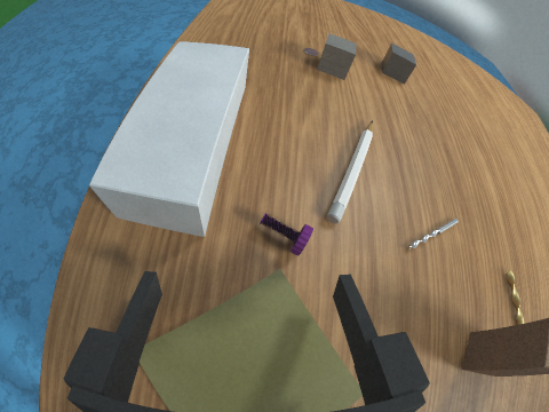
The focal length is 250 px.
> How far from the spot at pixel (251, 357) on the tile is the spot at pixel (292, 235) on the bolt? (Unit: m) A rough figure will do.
0.08 m
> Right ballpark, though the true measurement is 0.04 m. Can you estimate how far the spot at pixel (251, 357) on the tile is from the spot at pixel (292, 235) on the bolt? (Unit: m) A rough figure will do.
0.04 m
